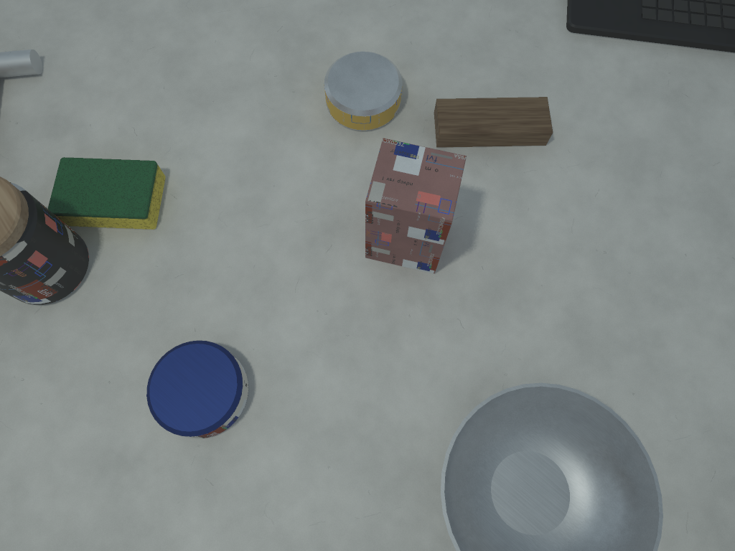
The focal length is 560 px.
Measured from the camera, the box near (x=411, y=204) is 45.6 cm away.
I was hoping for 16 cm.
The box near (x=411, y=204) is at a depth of 45.6 cm.
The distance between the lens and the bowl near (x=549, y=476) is 50.2 cm.
